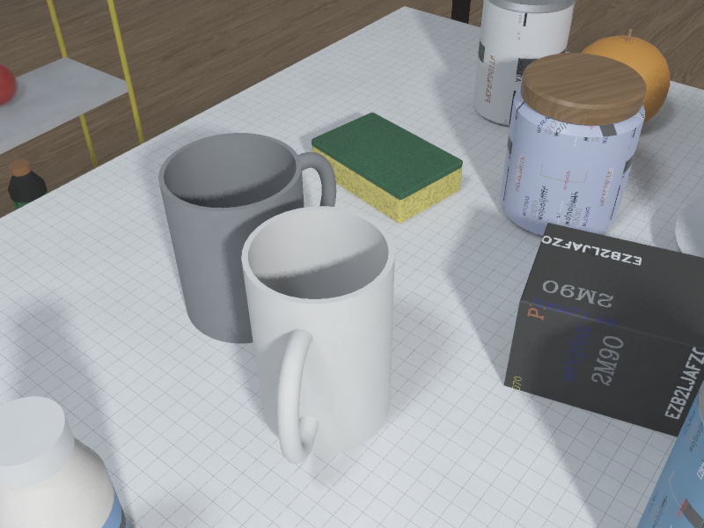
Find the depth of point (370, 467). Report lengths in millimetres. 387 mm
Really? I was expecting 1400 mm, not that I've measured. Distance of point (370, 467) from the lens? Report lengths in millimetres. 387 mm
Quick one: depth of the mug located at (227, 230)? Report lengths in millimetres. 399 mm
